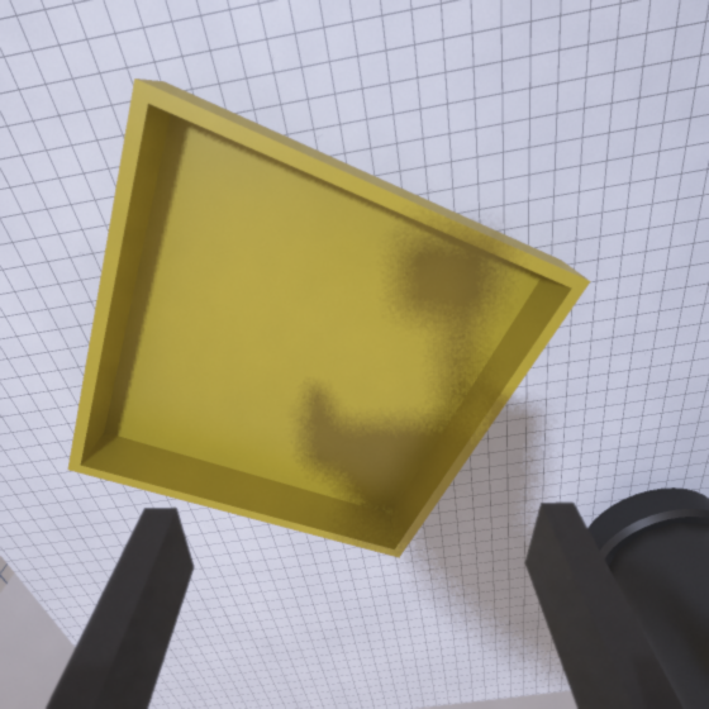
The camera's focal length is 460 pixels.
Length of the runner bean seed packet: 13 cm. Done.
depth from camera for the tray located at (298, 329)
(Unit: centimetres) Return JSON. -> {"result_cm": 22.6}
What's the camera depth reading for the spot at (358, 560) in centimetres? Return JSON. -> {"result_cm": 31.3}
